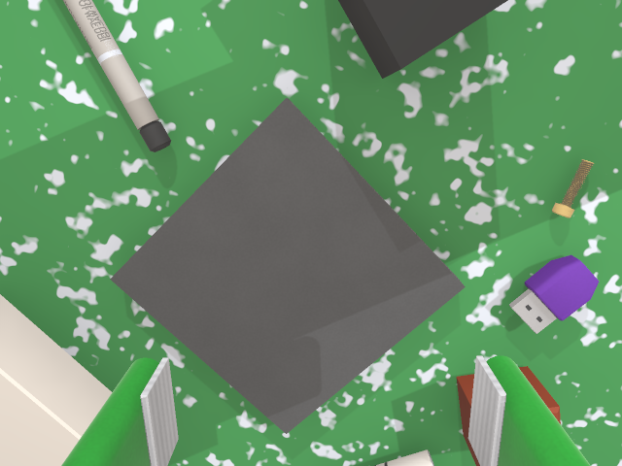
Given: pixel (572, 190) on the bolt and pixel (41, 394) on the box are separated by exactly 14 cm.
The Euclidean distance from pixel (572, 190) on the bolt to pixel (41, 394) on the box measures 14 cm.
